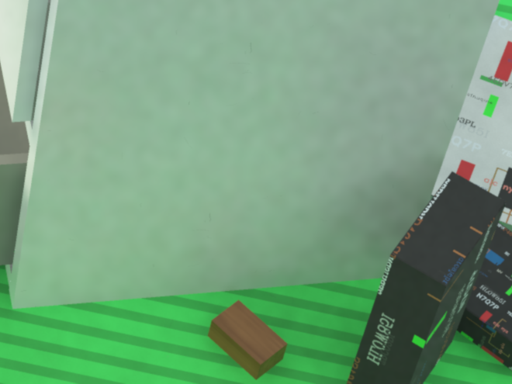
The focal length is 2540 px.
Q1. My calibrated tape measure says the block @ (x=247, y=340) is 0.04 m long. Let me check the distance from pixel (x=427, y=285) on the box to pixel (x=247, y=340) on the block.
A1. 0.13 m

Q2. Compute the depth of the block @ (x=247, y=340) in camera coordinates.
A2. Depth: 1.35 m.

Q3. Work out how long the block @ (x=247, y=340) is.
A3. No need to estimate: it's 0.04 m.

